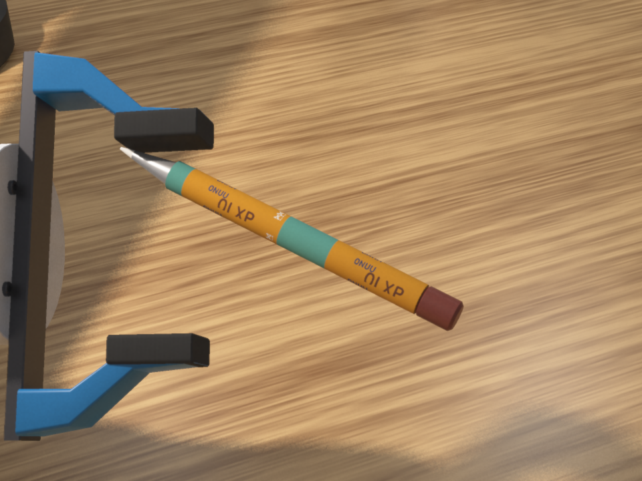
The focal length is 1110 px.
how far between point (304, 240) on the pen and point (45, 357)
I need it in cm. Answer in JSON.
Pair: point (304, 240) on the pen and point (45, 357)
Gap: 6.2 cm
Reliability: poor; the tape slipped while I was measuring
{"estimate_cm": 20.8}
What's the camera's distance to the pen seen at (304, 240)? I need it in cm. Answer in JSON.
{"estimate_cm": 35.3}
